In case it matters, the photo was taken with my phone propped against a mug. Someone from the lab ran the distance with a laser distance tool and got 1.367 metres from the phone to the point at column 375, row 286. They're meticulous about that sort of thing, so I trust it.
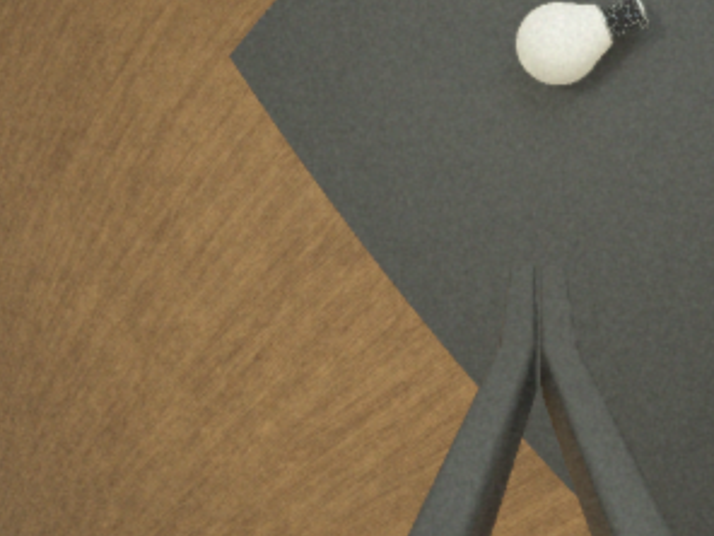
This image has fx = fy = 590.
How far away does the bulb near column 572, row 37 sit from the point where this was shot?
0.356 metres
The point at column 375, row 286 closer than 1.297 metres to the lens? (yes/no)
no
